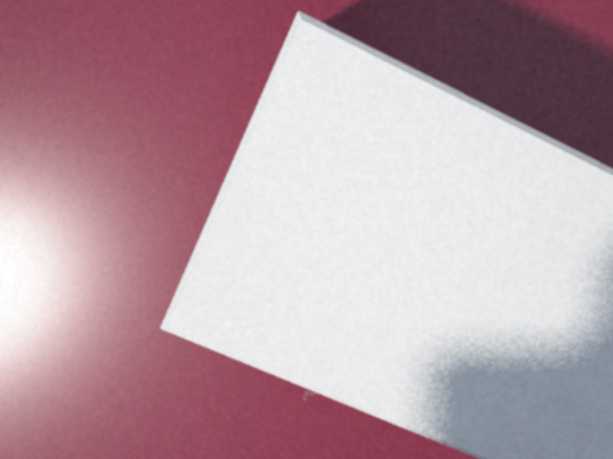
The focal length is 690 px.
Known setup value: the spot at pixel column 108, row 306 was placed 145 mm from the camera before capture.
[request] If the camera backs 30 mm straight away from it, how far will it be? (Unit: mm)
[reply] 175 mm
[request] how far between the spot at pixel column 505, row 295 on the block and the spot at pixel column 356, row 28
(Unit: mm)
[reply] 62 mm
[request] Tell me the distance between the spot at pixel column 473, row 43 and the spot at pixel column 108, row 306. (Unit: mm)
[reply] 91 mm
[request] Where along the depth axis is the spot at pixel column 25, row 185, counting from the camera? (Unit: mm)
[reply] 140 mm
